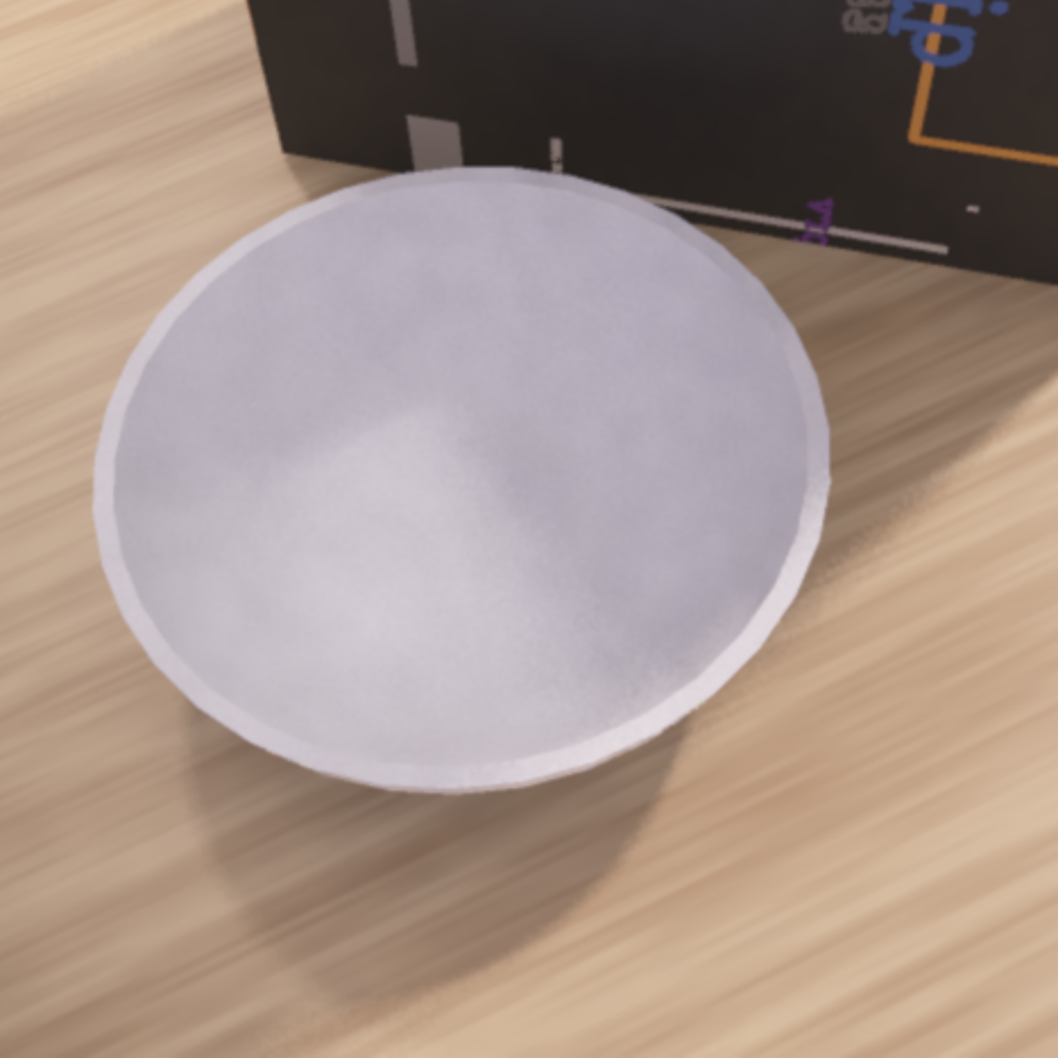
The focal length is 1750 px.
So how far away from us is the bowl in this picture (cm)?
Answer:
28 centimetres
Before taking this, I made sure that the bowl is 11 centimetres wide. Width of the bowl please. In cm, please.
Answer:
11 centimetres
